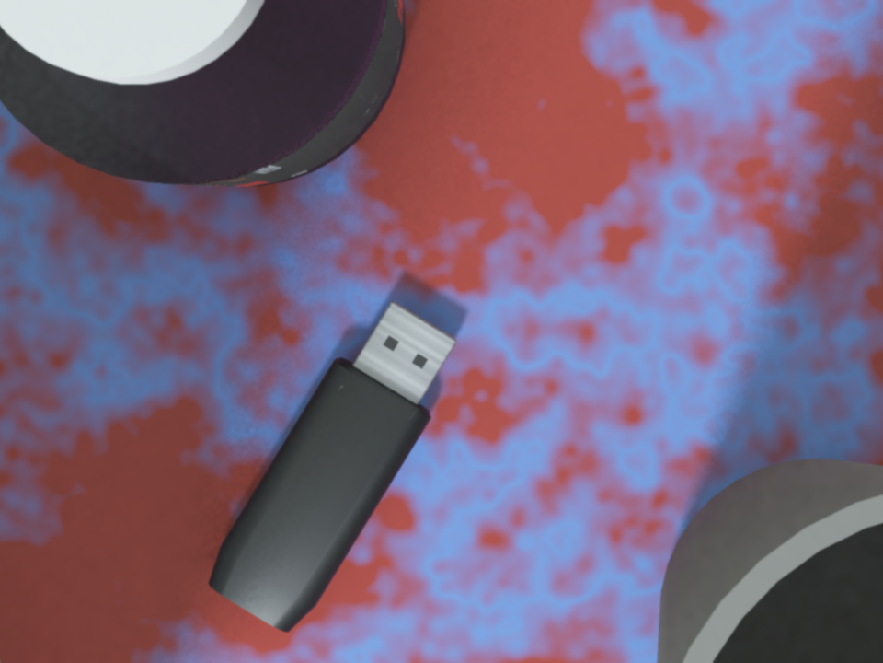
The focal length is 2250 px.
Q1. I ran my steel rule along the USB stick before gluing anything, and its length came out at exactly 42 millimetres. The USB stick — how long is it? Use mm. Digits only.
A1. 42

